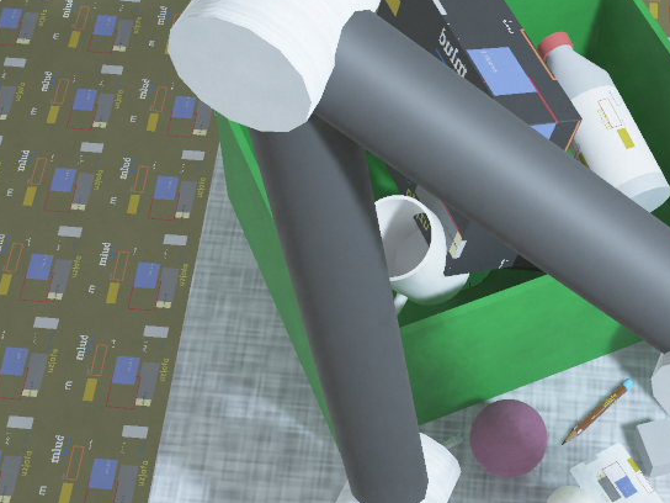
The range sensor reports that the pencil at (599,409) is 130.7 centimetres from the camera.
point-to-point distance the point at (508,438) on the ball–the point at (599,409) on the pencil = 11.7 centimetres
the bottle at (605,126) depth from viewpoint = 126.6 centimetres
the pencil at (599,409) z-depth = 130.7 centimetres
